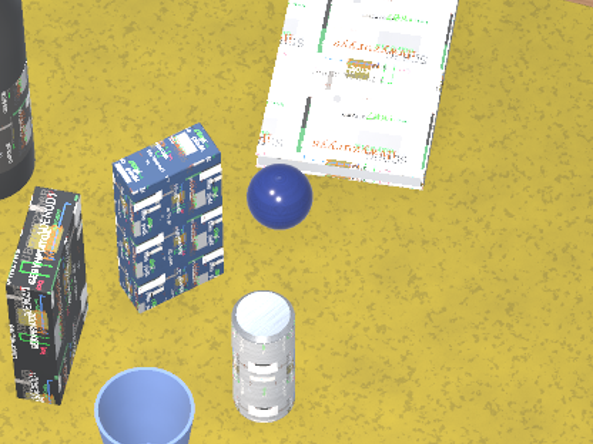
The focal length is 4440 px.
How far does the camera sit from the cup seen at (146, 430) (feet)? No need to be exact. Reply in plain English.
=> Roughly 12 feet.
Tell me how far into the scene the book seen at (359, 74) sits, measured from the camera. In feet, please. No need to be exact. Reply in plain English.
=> Maybe 13 feet.
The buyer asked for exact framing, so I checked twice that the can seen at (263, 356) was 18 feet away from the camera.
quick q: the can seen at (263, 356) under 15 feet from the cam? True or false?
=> False.
